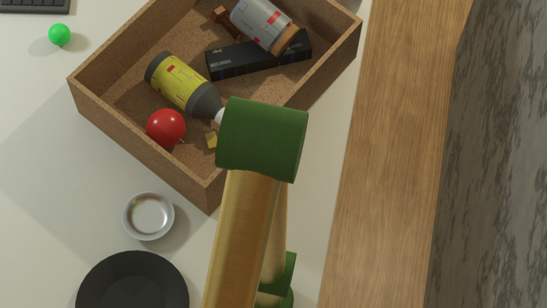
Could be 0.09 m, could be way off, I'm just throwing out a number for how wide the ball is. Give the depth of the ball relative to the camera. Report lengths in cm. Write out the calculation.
Actual size ≈ 3.9 cm
Opposite edges: (48, 34), (70, 34)
Apparent size = 70 − 48 = 22 px
Focal length ≈ 930 px
Depth = focal length × actual size / apparent size = 930 × 3.9 / 22 = 164.9 cm
